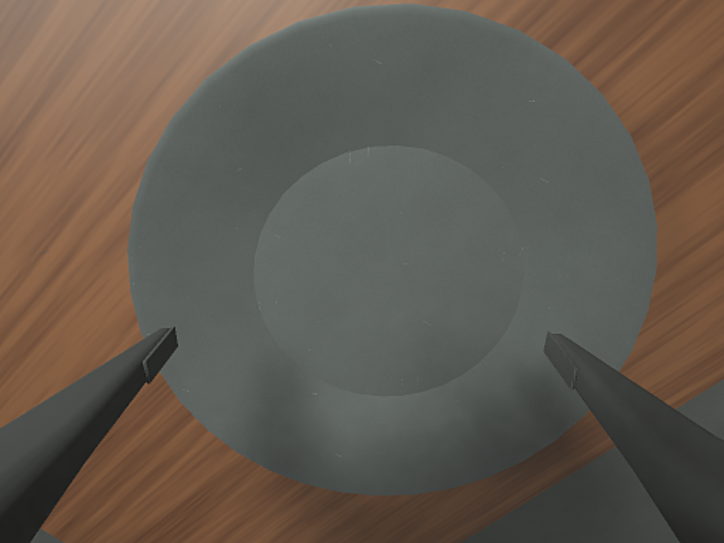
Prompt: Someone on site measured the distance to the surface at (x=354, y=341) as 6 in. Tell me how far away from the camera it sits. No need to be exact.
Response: 6 in

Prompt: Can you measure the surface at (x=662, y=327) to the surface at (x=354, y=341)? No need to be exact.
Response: 4 in

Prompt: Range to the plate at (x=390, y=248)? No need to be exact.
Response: 6 in

